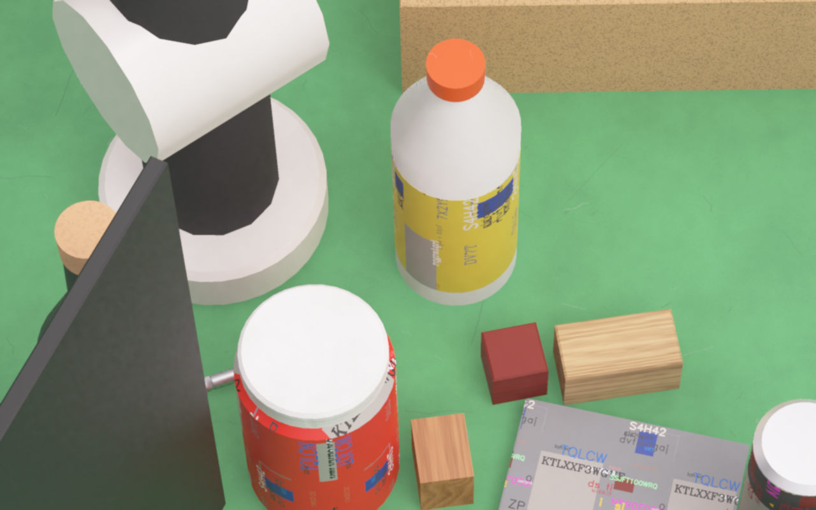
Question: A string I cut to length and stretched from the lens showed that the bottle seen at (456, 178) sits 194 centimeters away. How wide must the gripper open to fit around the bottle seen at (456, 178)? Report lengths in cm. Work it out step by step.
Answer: Depth ≈ 194.0 cm, as given
Edges: (392, 172), (519, 172)
Span in the image = 519 - 392 = 127 px
Focal length ≈ 2880 px
Physical span = depth × span in the image / focal length = 194.0 × 127 / 2880 = 8.6 cm
